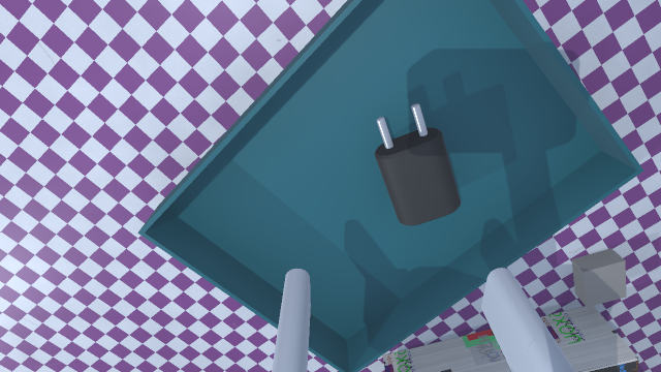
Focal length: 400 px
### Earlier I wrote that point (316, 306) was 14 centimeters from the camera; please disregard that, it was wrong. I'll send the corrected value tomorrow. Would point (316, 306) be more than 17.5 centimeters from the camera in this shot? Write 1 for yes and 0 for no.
1

